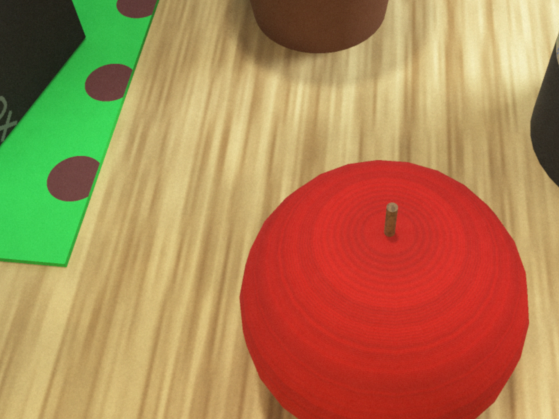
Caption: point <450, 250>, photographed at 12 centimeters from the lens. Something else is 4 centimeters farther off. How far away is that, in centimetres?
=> 16 centimeters.
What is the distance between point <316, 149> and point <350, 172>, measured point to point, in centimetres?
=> About 6.2 centimeters.
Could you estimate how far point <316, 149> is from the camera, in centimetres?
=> About 19.6 centimeters.
